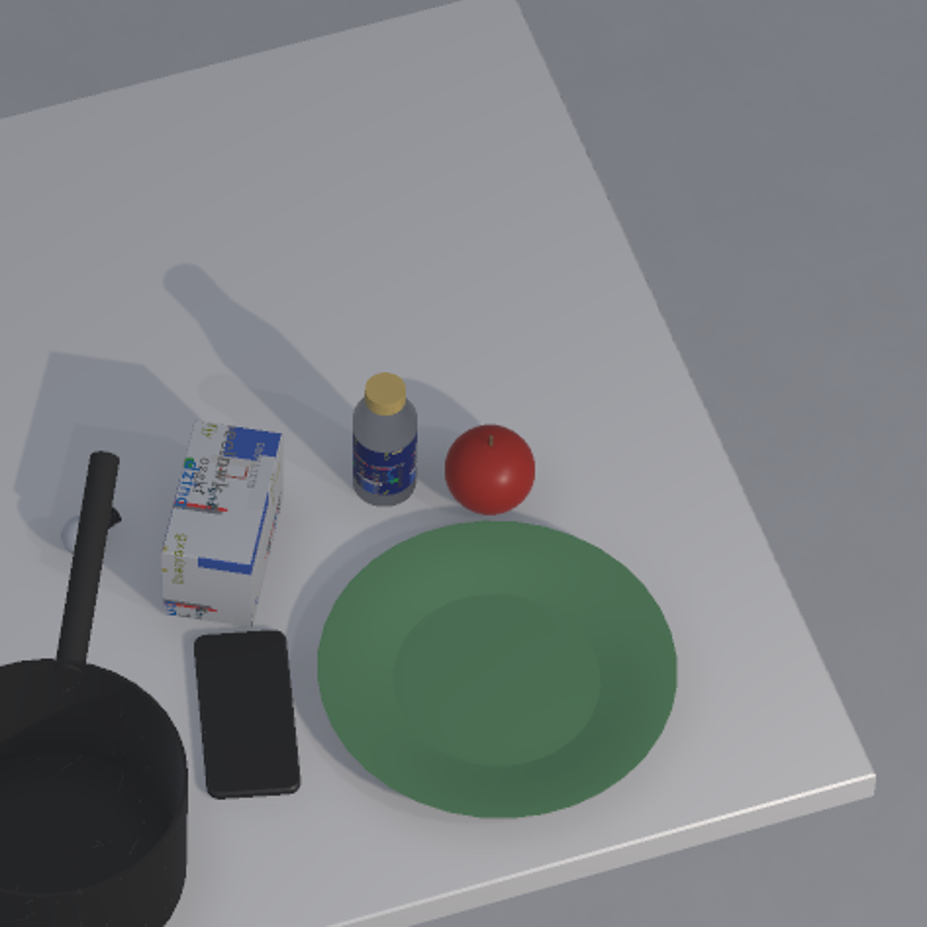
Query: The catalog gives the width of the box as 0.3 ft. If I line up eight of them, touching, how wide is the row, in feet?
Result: 2.4 ft.
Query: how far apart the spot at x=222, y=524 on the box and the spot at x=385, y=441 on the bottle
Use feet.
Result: 0.5 ft.
